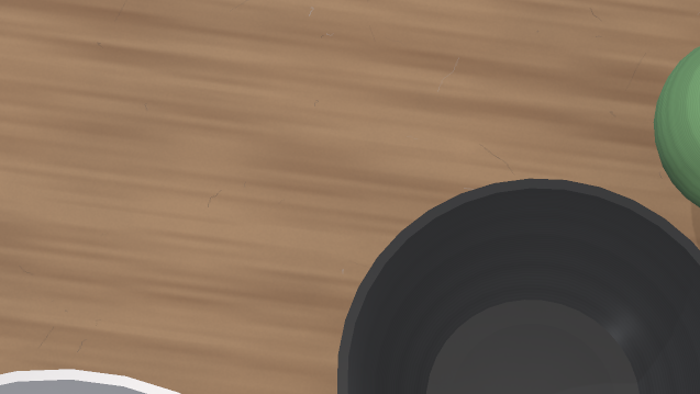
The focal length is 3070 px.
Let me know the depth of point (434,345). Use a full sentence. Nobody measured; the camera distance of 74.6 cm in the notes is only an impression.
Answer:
Point (434,345) has a depth from the camera of 91.2 cm.
